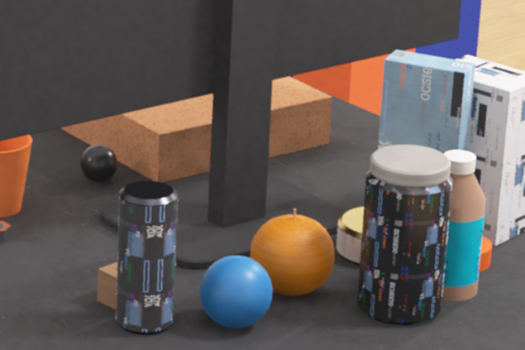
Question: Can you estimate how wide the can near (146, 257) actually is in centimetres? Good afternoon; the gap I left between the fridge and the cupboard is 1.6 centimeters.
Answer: 5

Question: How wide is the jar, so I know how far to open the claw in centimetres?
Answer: 8

